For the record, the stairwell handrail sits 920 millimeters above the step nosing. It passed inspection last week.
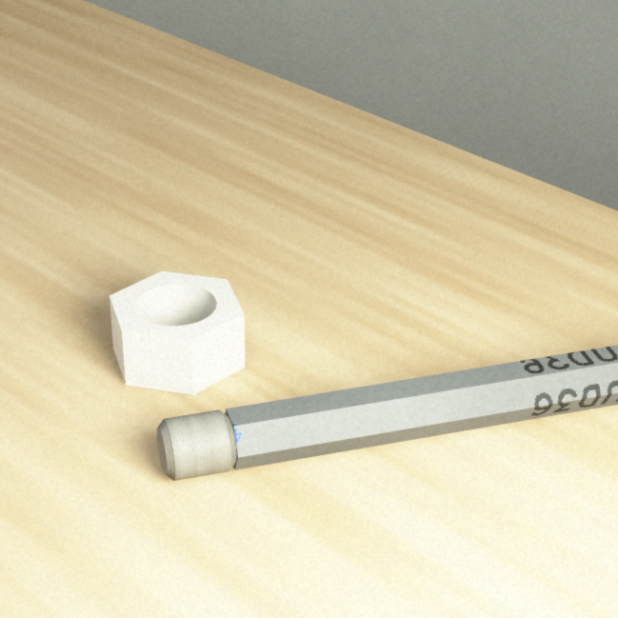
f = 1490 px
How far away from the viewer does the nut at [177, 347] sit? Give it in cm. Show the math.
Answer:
Actual size ≈ 2.0 cm
Edge pixels: (112, 333), (244, 333)
Size in pixels = 244 - 112 = 132 px
Distance = focal length × actual size / size in pixels = 1490 × 2.0 / 132 = 22.6 cm
